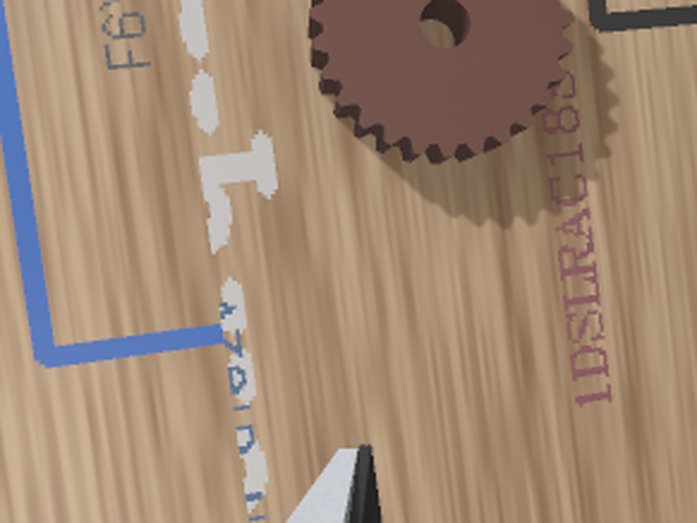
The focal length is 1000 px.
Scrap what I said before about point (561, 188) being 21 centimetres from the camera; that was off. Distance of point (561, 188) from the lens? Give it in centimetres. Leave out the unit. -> 18.2
